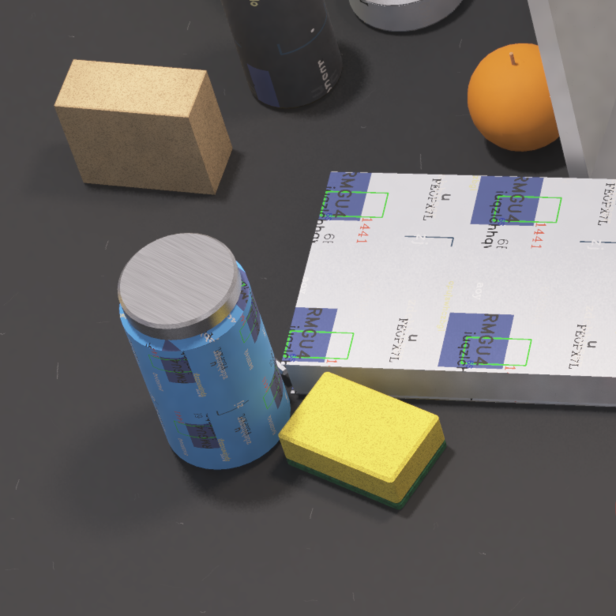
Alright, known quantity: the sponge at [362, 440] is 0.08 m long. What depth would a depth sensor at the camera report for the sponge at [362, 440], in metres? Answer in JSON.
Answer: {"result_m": 2.09}
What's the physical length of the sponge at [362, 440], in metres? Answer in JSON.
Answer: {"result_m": 0.08}
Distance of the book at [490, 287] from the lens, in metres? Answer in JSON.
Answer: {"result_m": 2.15}
